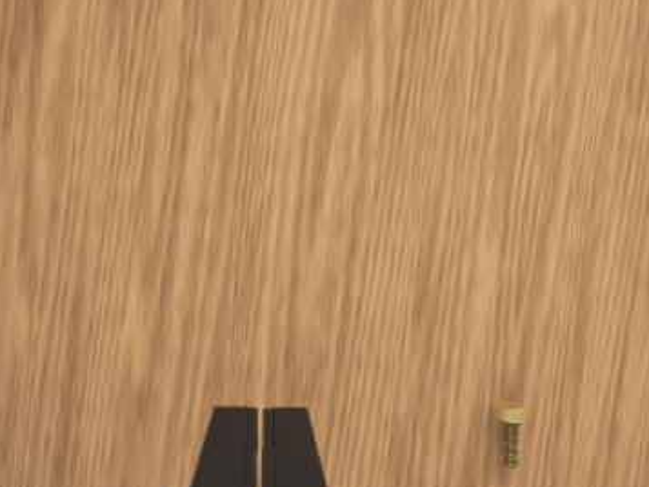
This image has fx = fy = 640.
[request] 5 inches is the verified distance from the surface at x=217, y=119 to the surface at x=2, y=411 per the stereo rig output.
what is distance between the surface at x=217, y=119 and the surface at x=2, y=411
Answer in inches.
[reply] Going straight from the surface at x=217, y=119 to the surface at x=2, y=411 covers 5 inches.
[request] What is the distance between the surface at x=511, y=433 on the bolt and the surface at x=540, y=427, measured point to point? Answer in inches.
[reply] The distance from the surface at x=511, y=433 on the bolt to the surface at x=540, y=427 is 0.6 inches.
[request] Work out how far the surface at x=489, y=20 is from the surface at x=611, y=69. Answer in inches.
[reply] A straight line from the surface at x=489, y=20 to the surface at x=611, y=69 would be 1.8 inches long.
